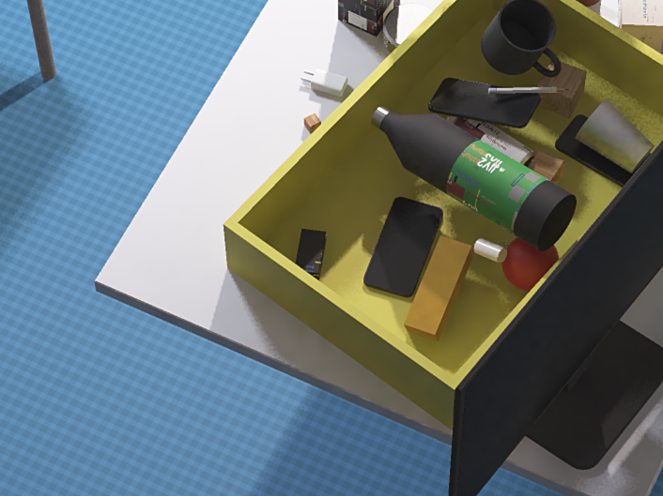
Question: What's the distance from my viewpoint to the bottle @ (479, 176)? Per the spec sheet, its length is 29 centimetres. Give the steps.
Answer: Real size = 29.0 cm (your figure)
Opposite edges: (375, 113), (566, 228)
Apparent size = sqrt((566 - 375)^2 + (228 - 113)^2) = 223 px
Focal length ≈ 2510 px
Distance = focal length * real size / apparent size = 2510 * 29.0 / 223 = 326.4 cm
